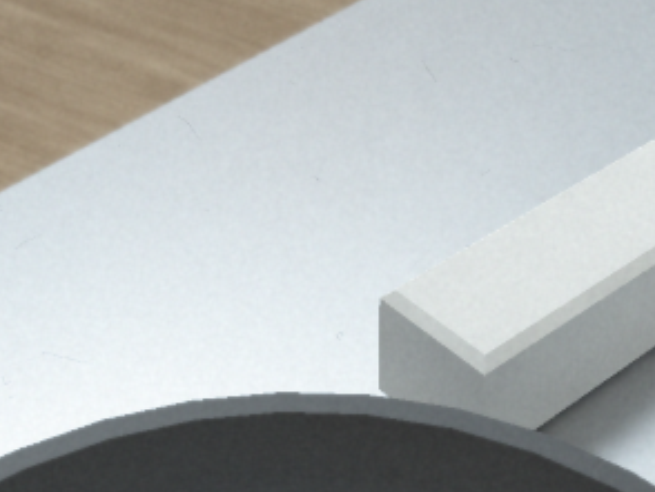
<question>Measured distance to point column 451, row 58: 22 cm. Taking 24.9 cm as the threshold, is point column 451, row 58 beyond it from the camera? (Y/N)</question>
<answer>N</answer>
